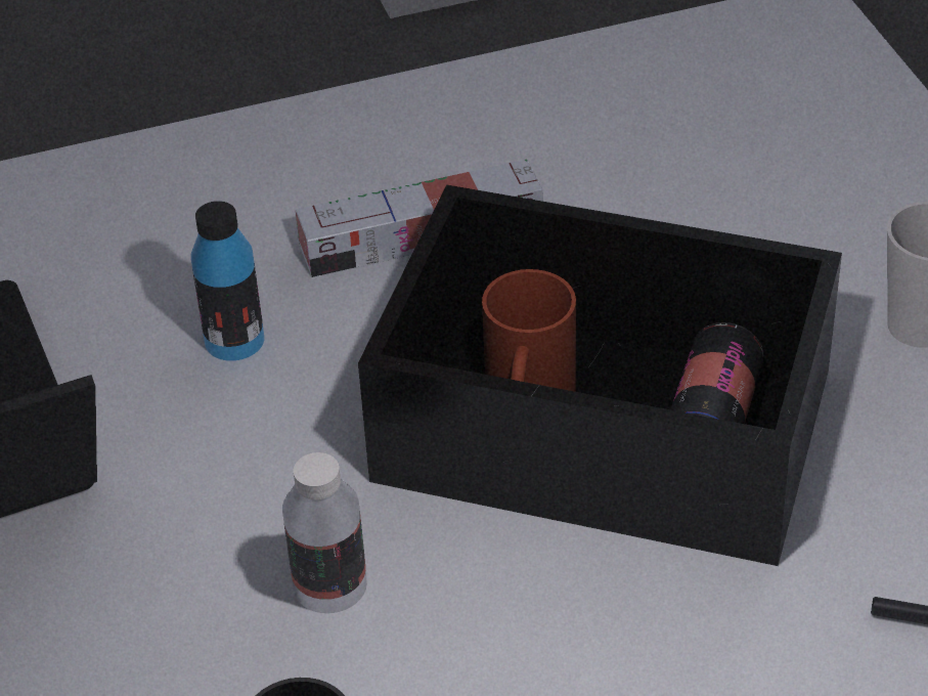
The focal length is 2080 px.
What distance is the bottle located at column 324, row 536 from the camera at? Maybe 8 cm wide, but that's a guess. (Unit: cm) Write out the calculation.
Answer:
Physical size ≈ 5.1 cm
Opposite edges: (285, 537), (361, 528)
Size in the image = sqrt((361 - 285)^2 + (537 - 528)^2) = 77 px
Depth = focal length * physical size / size in the image = 2080 * 5.1 / 77 = 137.8 cm
